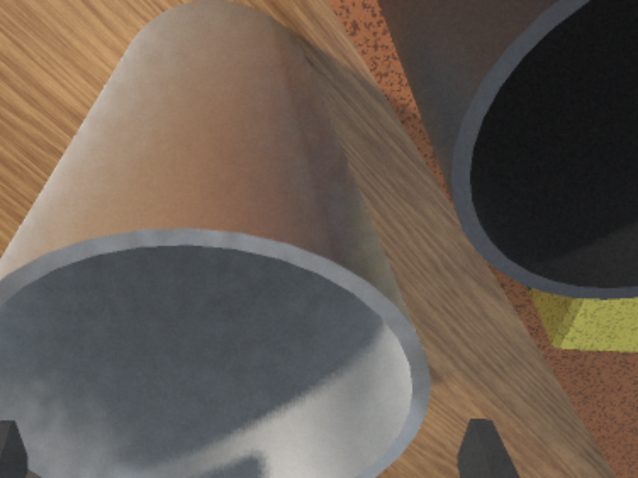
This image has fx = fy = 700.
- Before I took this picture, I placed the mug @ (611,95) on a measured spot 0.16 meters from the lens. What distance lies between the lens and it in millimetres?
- 160 mm
